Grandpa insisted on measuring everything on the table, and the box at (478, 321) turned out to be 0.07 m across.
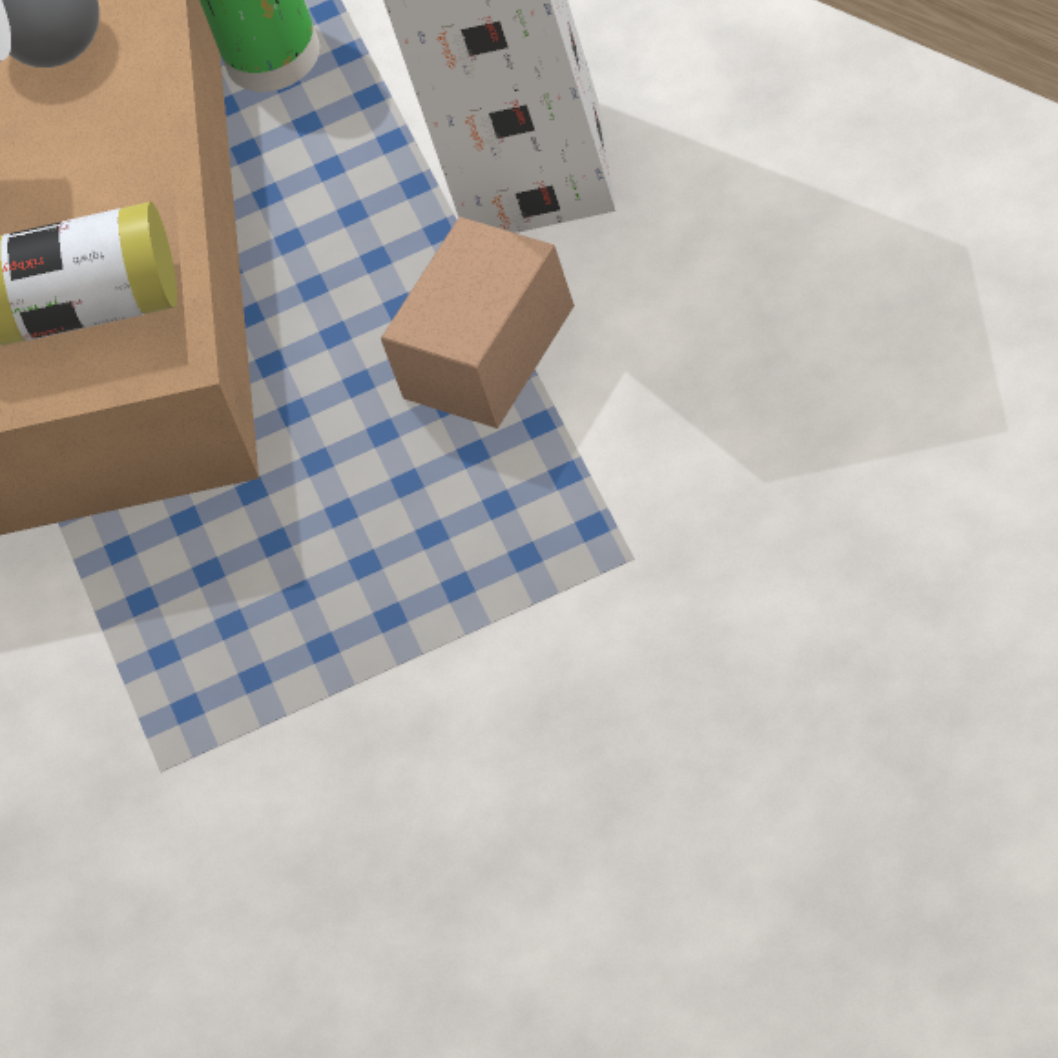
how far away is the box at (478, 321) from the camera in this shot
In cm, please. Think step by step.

True span ≈ 7.0 cm (from the question)
Opposite edges: (417, 283), (539, 359)
Span in the image = √((539 − 417)² + (359 − 283)²) = 144 px
Focal length ≈ 4750 px
Distance = focal length × true span ÷ span in the image = 4750 × 7.0 ÷ 144 = 230.9 cm
